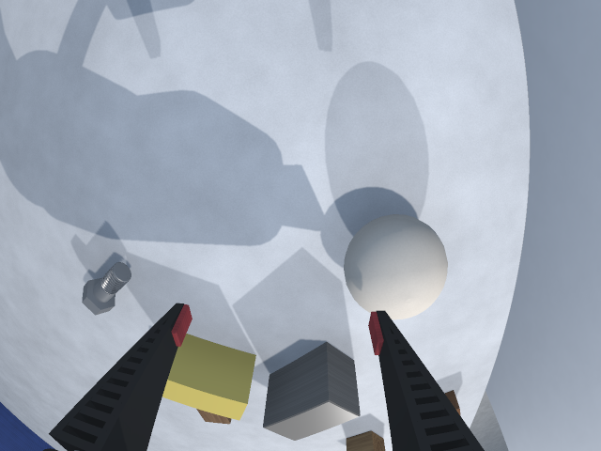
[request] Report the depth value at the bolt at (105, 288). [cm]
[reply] 18.7 cm
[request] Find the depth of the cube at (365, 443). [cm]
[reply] 28.7 cm
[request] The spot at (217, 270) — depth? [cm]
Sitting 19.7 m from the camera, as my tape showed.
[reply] It looks closer to 19.7 cm, so I'd double-check that 19.7 m.
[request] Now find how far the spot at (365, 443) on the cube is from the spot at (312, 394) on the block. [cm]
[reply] 17.7 cm
